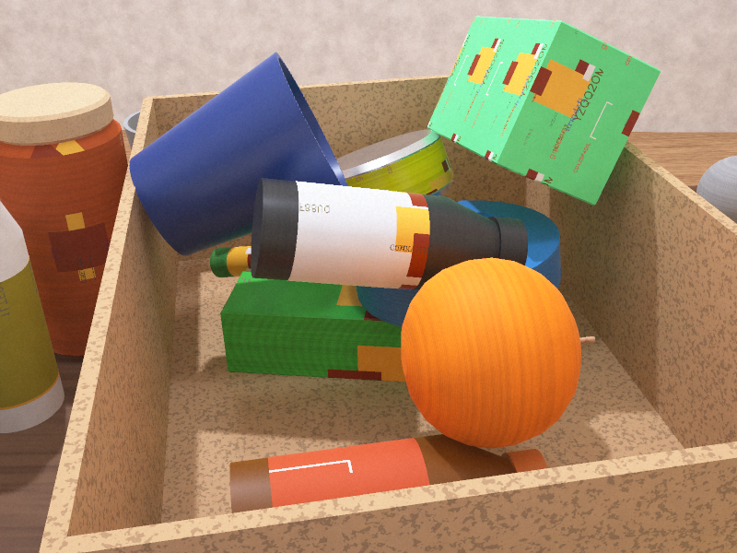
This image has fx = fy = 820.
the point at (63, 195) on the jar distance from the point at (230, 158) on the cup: 4.1 in.
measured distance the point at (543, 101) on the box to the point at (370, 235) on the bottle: 4.5 in.
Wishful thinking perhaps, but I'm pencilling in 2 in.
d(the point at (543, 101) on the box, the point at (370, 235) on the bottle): 4.5 in.
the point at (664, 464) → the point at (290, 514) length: 3.9 in.
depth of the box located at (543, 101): 15.4 in.
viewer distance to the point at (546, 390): 11.9 in.
